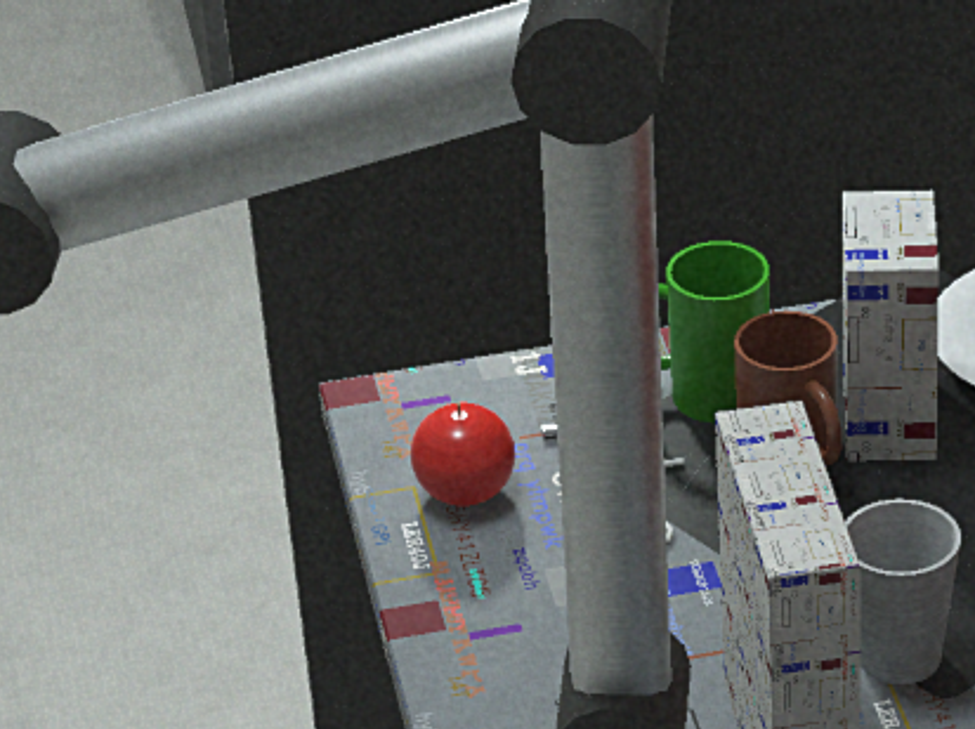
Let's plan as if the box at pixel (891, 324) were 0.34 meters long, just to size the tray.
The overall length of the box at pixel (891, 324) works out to 0.18 meters.
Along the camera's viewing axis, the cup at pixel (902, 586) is 2.33 meters out.
